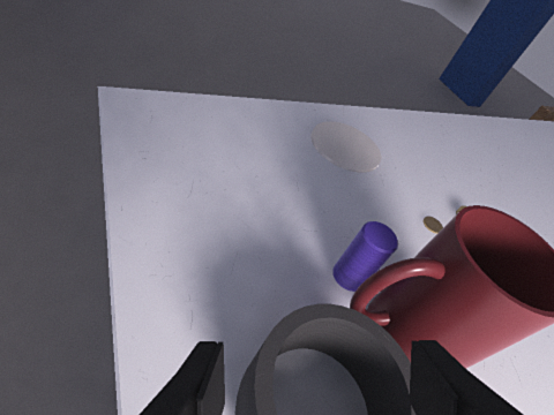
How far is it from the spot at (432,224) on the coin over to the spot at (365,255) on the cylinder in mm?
About 156 millimetres
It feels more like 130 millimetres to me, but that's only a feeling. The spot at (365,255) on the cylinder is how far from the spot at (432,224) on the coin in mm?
About 156 millimetres
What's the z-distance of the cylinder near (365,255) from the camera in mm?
About 246 millimetres
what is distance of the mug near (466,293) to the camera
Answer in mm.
About 179 millimetres
